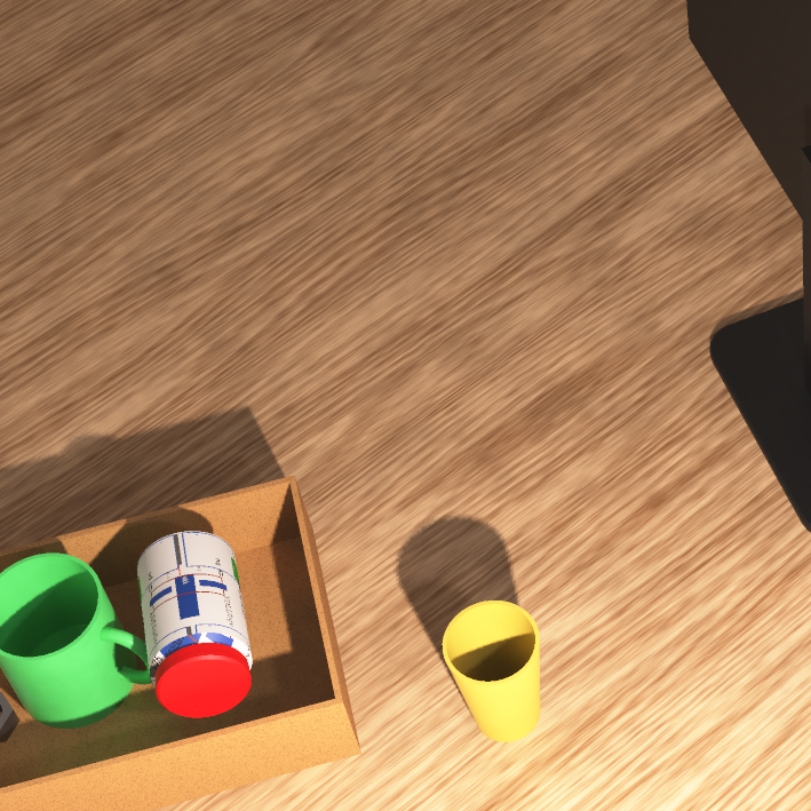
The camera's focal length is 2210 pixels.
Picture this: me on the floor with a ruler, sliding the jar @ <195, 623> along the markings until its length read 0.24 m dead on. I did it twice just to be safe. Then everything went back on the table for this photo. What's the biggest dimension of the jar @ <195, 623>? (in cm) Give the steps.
True size = 24.0 cm (from the question)
So the length is 24.0 cm.
